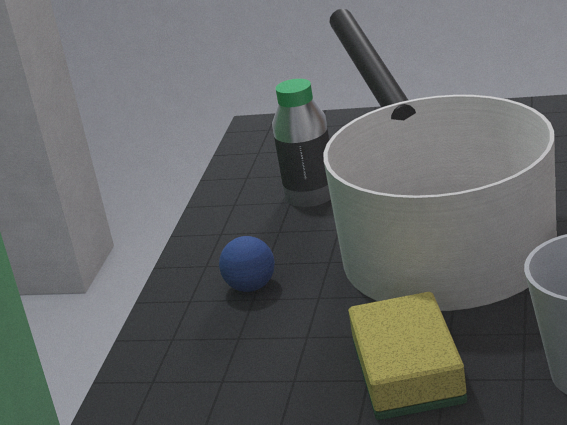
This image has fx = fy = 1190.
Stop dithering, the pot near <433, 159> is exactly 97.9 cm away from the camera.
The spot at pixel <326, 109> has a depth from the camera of 312 cm.
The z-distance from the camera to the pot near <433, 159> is 97.9 cm.
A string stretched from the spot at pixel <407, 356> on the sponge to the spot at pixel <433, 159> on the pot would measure 25.7 cm.
